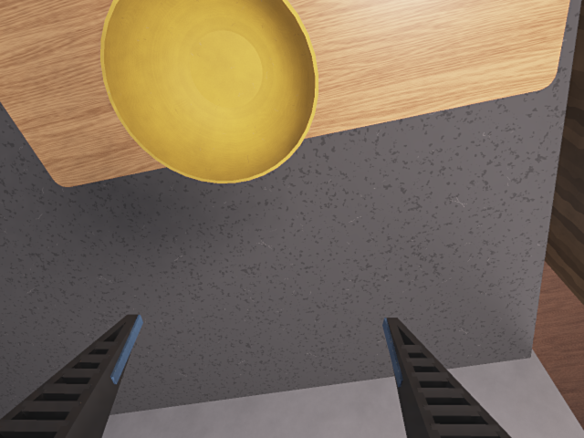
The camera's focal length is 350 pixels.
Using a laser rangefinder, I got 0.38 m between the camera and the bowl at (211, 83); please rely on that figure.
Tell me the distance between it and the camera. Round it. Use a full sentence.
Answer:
The bowl at (211, 83) has a depth from the camera of 0.38 m.
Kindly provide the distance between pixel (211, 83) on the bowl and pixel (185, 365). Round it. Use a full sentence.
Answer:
Measured in 3D, the distance from pixel (211, 83) on the bowl to pixel (185, 365) is 0.55 m.
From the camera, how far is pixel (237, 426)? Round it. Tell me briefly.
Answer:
Along the camera's viewing axis, pixel (237, 426) is 0.7 m out.
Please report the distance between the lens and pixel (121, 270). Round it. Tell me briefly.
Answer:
The depth of pixel (121, 270) is 0.55 m.
